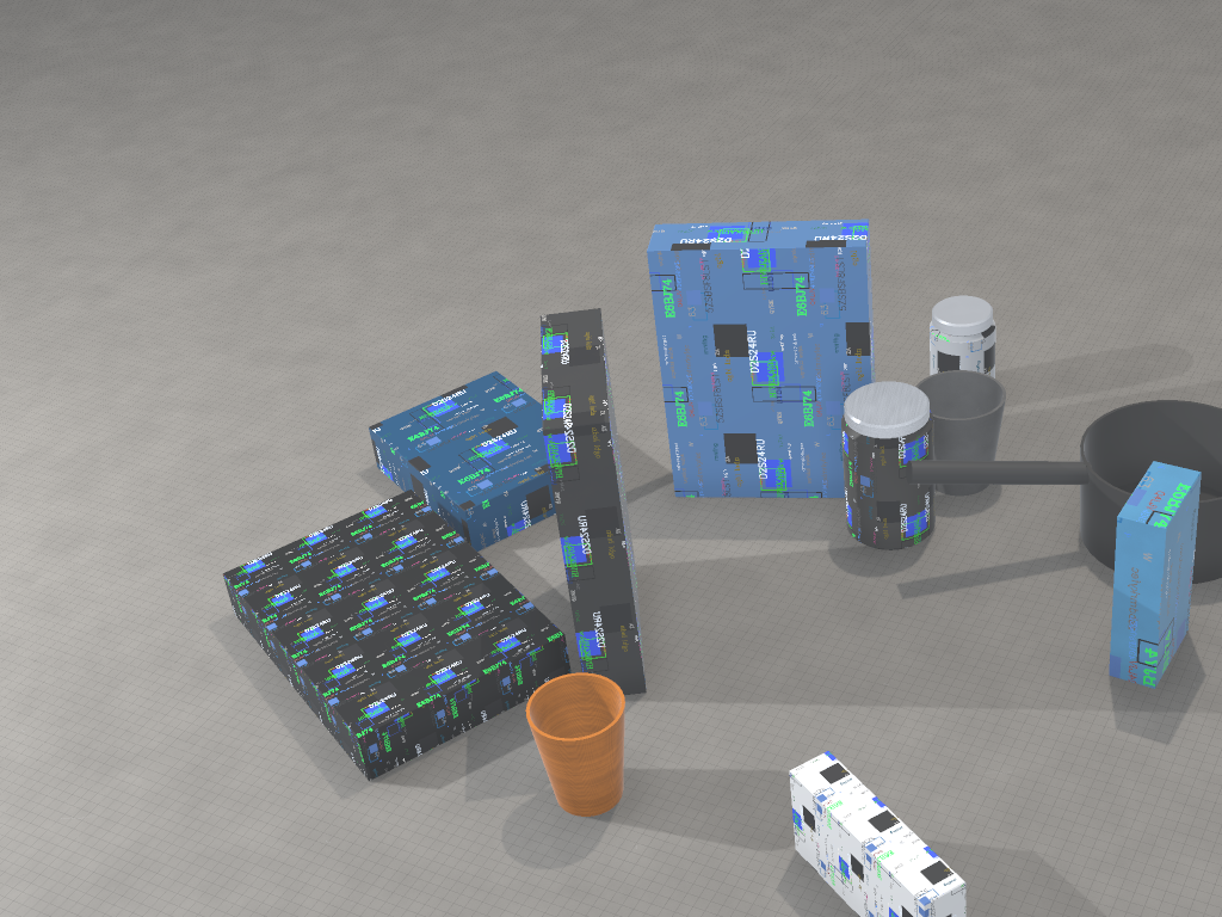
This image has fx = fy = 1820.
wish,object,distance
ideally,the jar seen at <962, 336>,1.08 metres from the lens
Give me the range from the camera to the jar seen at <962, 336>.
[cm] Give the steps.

Actual size ≈ 6.7 cm
Opposite edges: (930, 337), (994, 337)
Size in the image = 994 - 930 = 64 px
Distance from the camera = focal length × actual size / size in the image = 1820 × 6.7 / 64 = 190.5 cm
